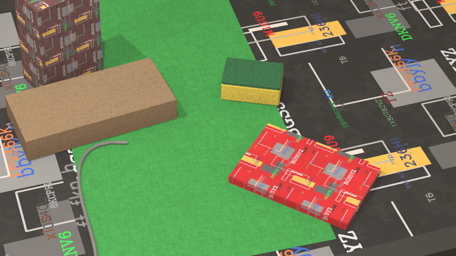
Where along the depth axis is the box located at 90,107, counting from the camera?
The depth is 5.1ft.
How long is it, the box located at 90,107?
I'd put the box located at 90,107 at 0.7ft.
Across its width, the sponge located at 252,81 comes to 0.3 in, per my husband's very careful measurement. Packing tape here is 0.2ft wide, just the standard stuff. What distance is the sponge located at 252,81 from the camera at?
Close to 5.3ft.
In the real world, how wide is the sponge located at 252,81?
0.3 in can't be right. It looks like about 0.3ft.
